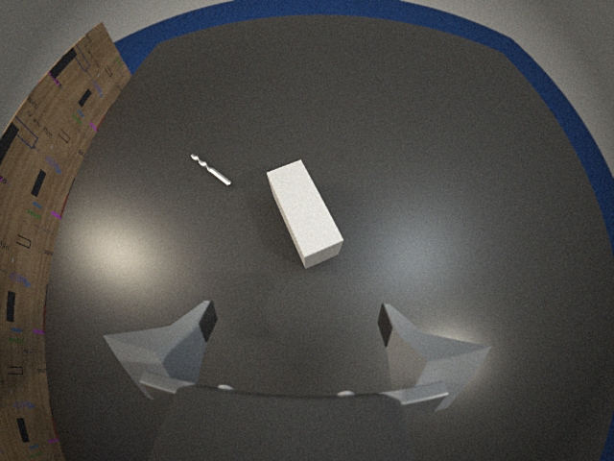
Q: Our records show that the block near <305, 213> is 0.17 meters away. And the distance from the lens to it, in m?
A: 0.17 meters
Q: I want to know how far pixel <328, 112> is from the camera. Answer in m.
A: 0.258 meters
